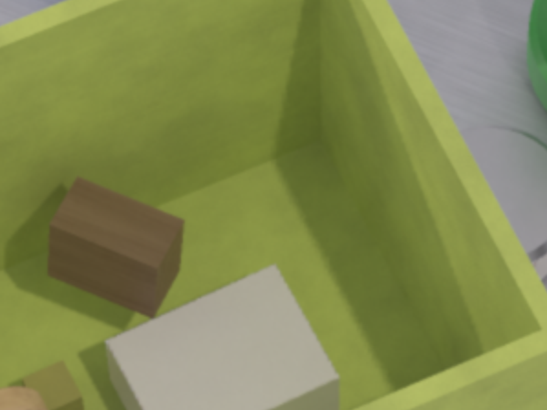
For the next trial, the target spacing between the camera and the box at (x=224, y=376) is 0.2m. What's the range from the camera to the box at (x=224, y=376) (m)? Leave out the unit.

1.9

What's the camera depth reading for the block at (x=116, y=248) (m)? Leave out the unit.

1.9

